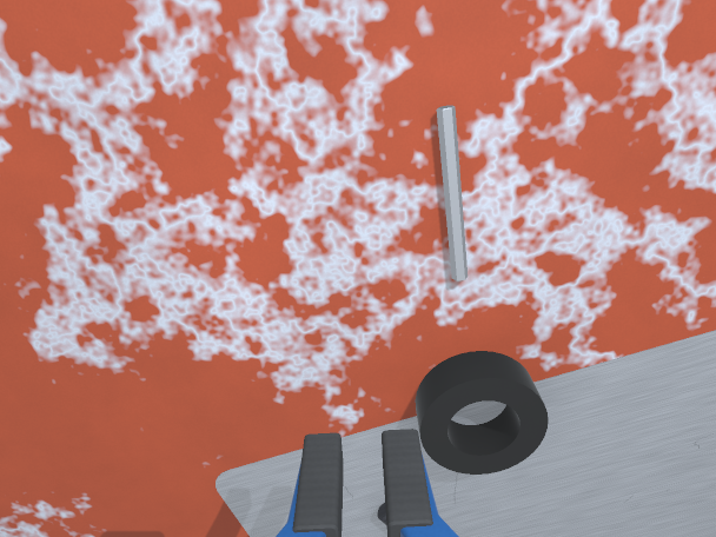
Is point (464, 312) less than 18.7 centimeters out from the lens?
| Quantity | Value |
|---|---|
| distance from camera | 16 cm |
Yes.
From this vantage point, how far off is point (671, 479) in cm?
19.4 centimeters.
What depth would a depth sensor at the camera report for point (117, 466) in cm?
18.9 centimeters.
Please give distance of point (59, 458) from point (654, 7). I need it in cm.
I get 23.6 centimeters.
